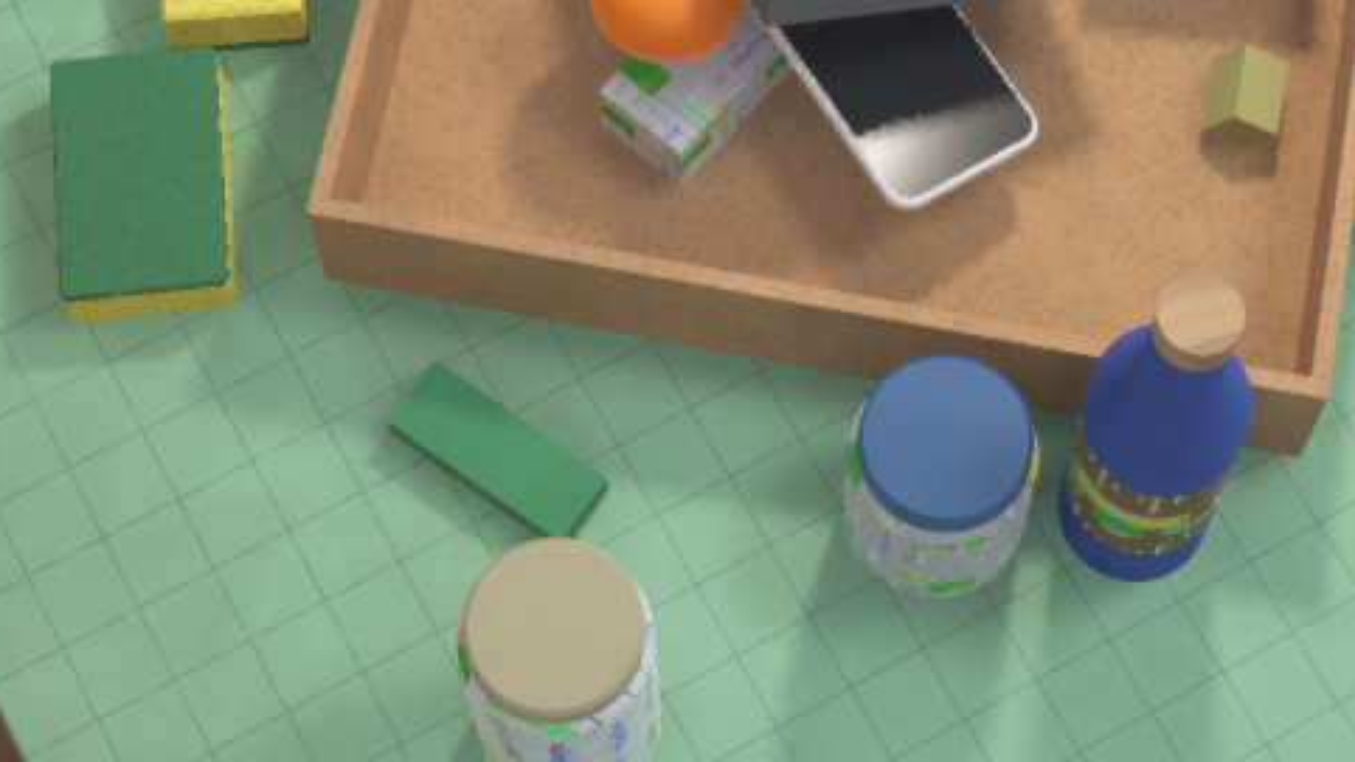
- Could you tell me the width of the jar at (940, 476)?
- 0.07 metres
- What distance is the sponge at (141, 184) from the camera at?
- 1.47 metres
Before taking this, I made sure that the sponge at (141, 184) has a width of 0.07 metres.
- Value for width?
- 0.07 metres
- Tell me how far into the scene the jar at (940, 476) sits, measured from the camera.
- 1.39 metres
